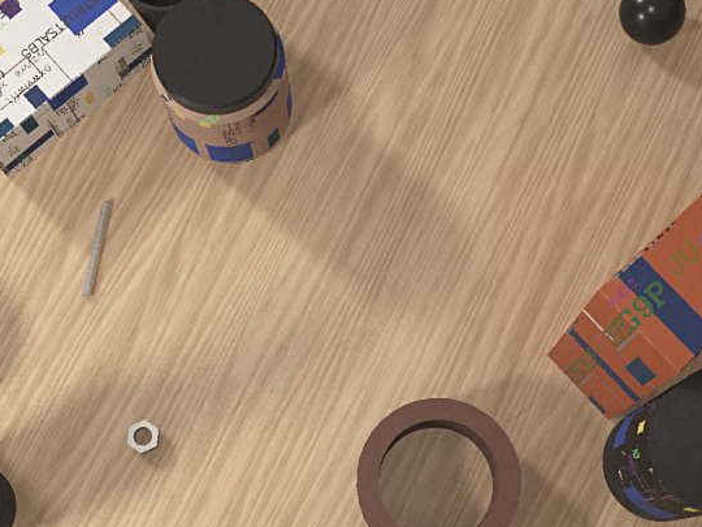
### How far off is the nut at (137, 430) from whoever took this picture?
91.4 cm.

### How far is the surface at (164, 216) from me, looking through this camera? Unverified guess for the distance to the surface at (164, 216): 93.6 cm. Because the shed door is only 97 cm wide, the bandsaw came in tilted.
95.4 cm.

